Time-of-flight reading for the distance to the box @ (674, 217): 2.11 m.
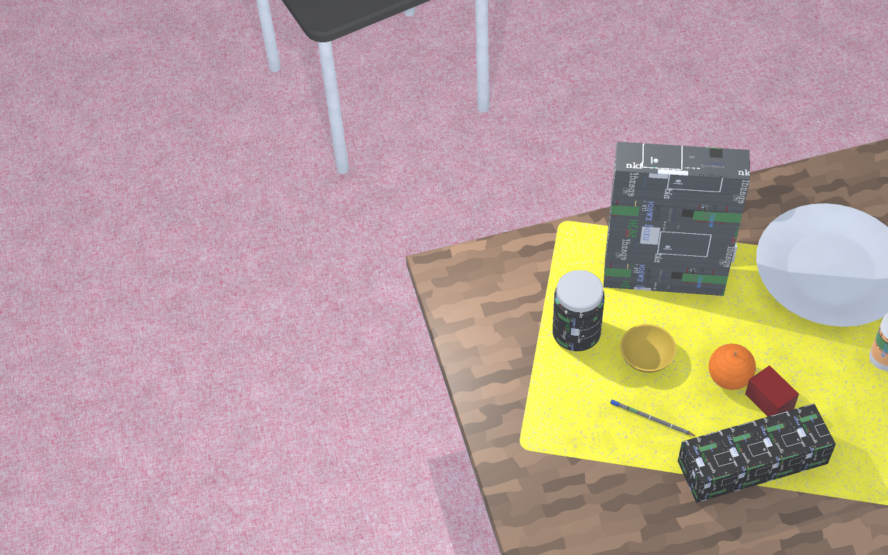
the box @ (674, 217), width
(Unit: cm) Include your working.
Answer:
Distance from the camera ≈ 211.0 cm (your figure)
Edge pixels: (610, 213), (739, 223)
Size in pixels = √((739 − 610)² + (223 − 213)²) = 129 px
Focal length ≈ 1400 px
Physical size = distance from the camera × size in pixels / focal length = 211.0 × 129 / 1400 = 19.4 cm
